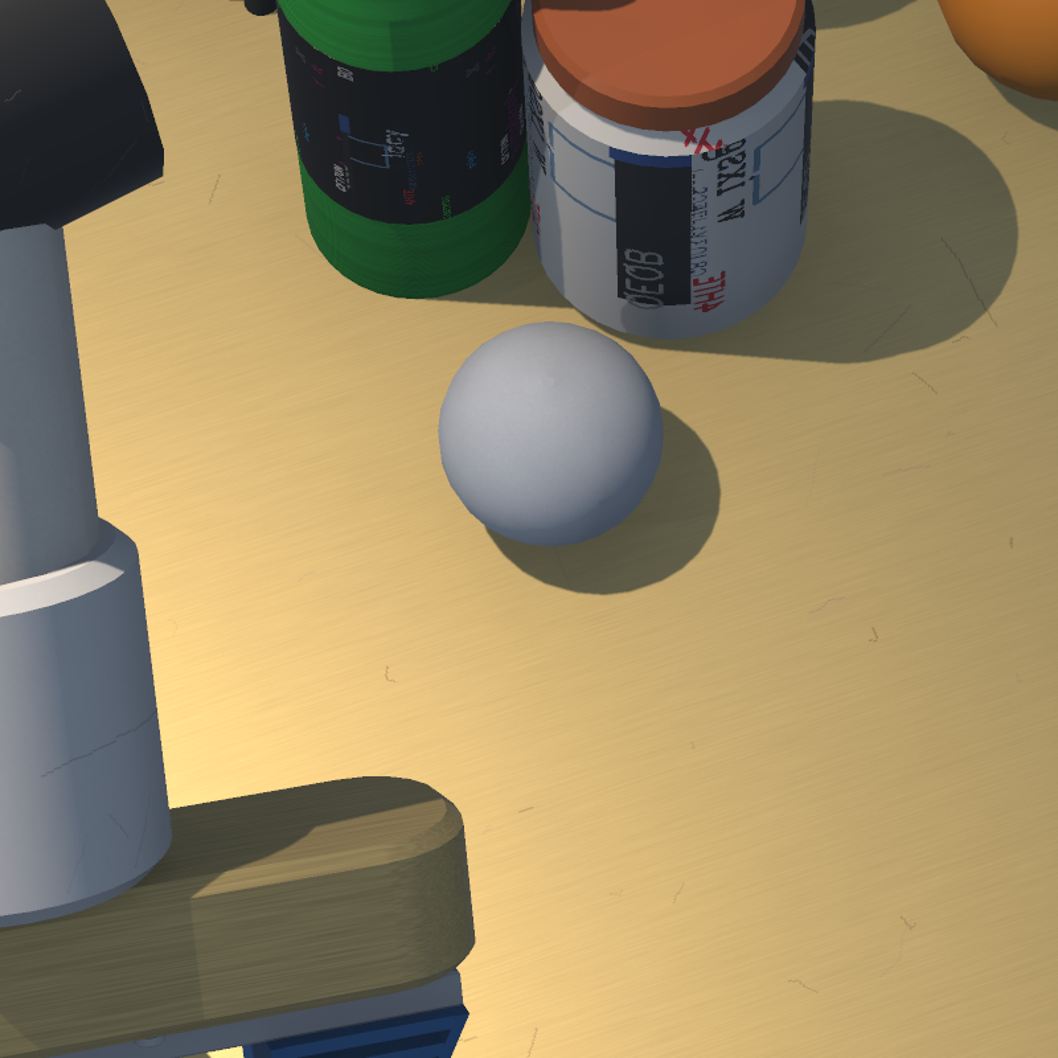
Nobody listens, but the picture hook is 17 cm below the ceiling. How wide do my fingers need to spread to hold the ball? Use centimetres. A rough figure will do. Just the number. 6
